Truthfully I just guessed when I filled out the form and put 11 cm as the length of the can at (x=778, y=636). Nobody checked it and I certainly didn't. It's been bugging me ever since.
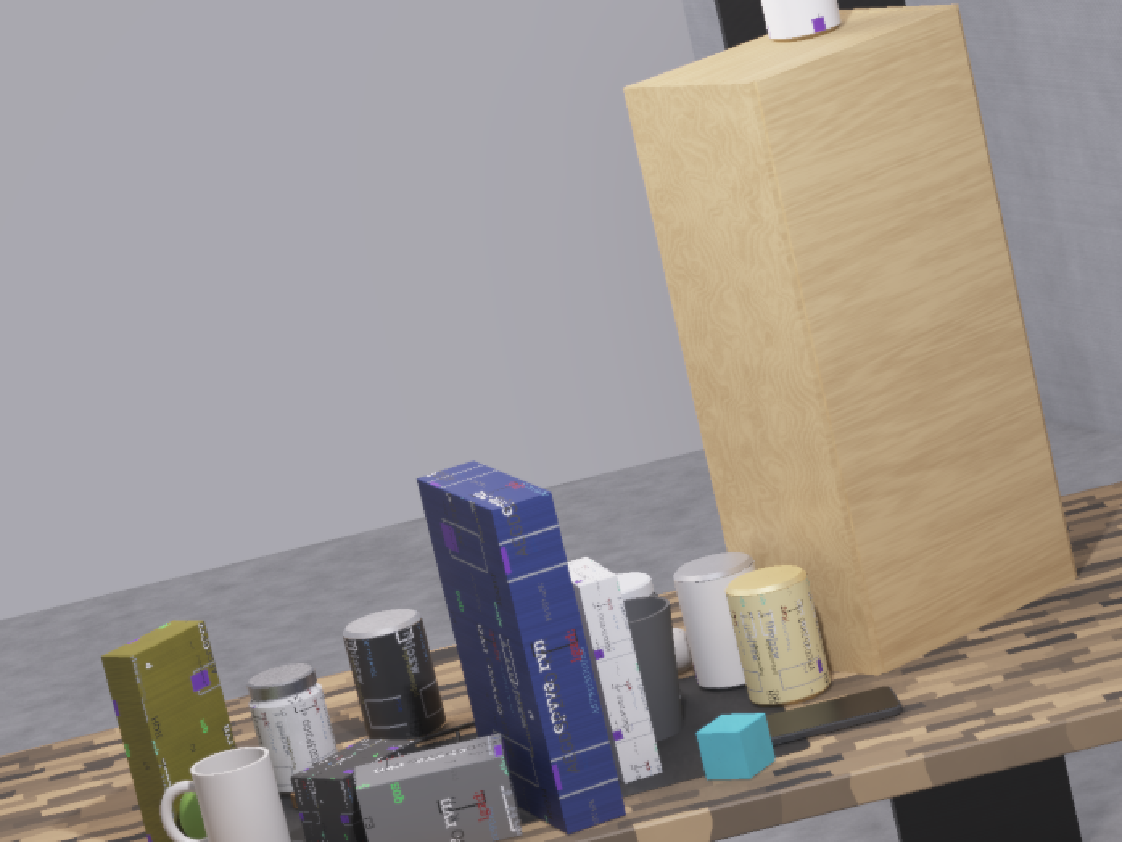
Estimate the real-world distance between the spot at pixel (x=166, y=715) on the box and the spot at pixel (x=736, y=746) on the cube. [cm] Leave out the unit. 52
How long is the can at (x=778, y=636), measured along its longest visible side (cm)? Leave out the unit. 12
